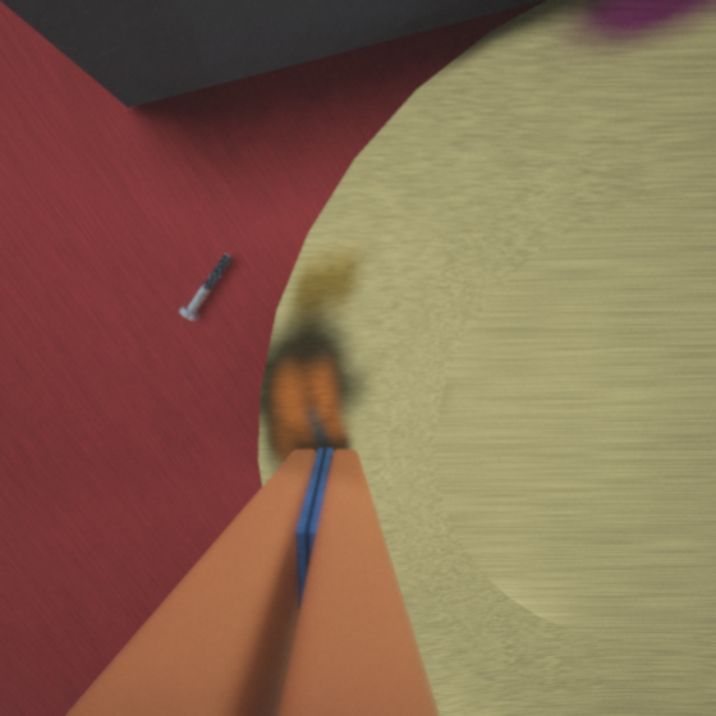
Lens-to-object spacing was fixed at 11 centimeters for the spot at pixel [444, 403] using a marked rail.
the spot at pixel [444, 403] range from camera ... 11 centimeters
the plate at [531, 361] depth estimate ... 10.8 centimeters
